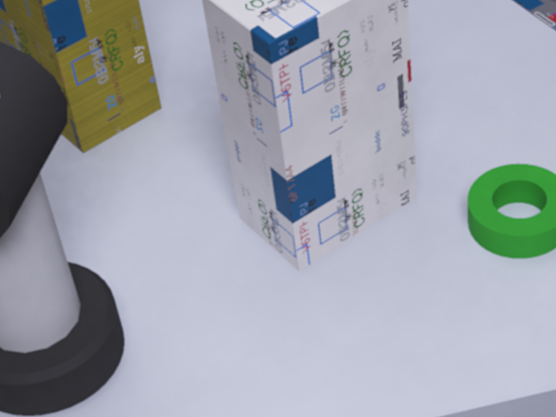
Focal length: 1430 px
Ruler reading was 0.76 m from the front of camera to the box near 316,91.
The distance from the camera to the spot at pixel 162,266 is 0.85 m.
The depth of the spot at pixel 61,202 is 0.899 m.
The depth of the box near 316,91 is 0.76 m.
